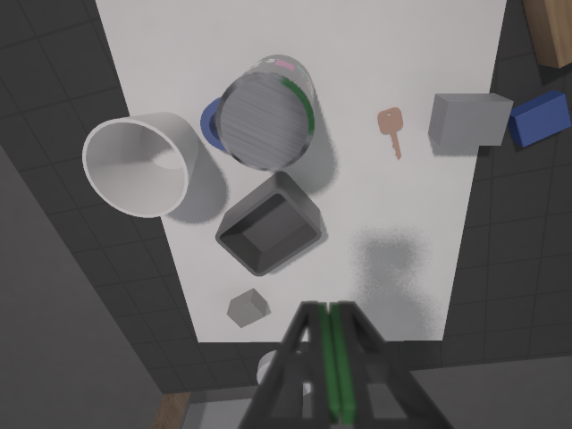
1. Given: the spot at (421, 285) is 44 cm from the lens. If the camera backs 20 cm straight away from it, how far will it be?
64 cm
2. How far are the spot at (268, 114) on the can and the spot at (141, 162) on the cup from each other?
around 19.6 cm
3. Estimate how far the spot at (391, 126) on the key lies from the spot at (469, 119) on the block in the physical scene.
around 6.8 cm
